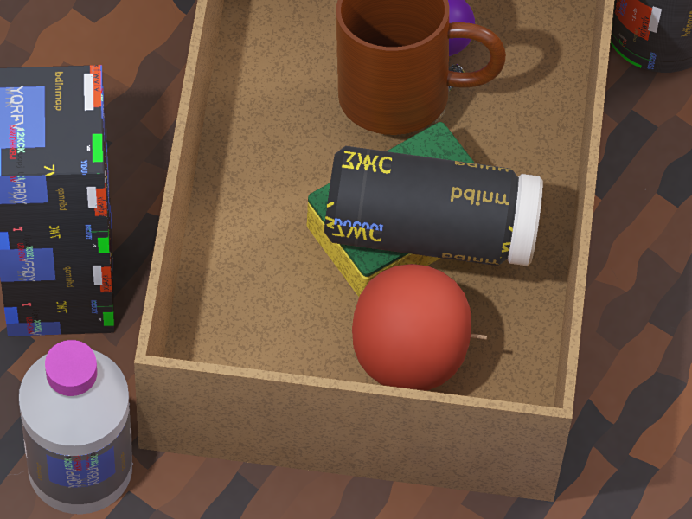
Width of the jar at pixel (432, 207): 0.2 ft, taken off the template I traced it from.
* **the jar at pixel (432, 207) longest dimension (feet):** 0.4
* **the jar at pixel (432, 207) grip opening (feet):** 0.2
